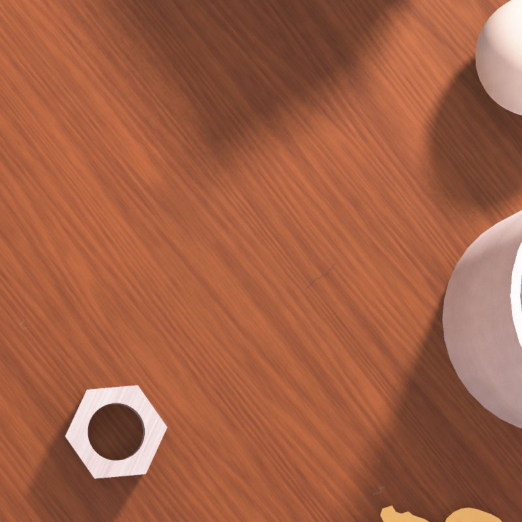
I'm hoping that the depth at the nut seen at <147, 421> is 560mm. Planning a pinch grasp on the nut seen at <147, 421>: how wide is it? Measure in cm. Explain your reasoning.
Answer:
Distance from the camera ≈ 64.5 cm
Edge pixels: (65, 436), (166, 427)
Apparent span = √((166 - 65)² + (436 - 427)²) = 101 px
Focal length ≈ 1790 px
True span = distance from the camera · apparent span / focal length = 64.5 · 101 / 1790 = 3.6 cm
